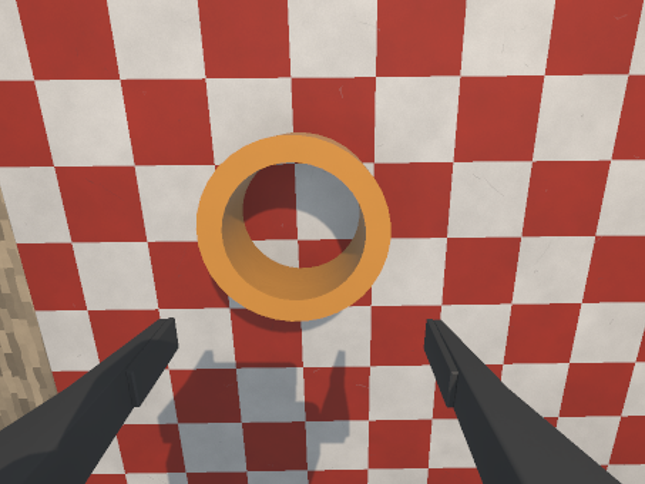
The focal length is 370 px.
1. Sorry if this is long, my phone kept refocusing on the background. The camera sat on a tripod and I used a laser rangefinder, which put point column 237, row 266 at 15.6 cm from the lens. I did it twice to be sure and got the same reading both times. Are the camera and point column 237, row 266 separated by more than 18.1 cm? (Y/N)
N.
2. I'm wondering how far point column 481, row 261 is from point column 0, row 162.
~23.7 cm.
